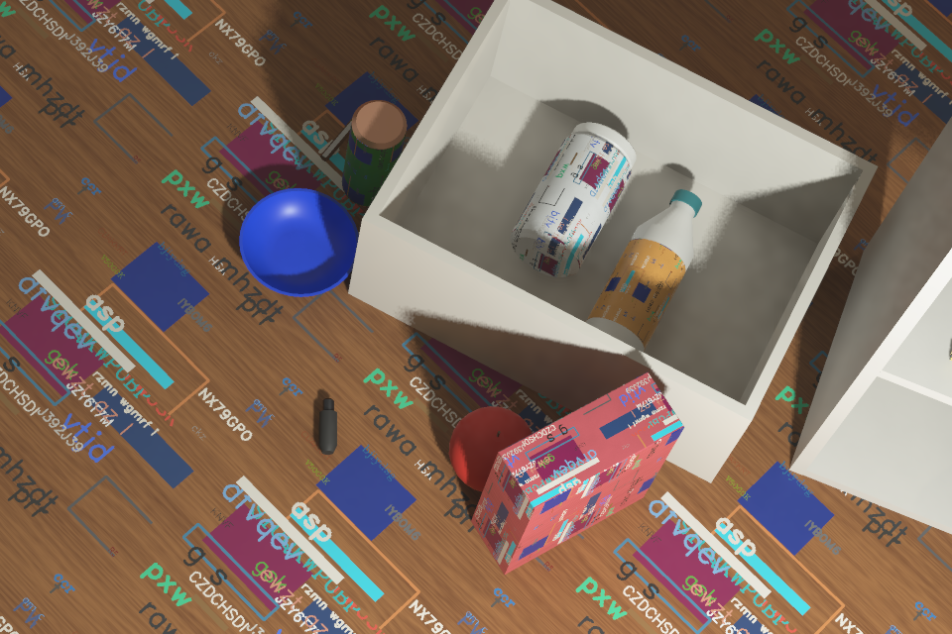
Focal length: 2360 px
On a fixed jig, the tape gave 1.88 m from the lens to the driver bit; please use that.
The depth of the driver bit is 1.88 m.
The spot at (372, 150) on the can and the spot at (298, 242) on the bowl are 0.11 m apart.
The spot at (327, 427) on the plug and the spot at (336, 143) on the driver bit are 0.24 m apart.
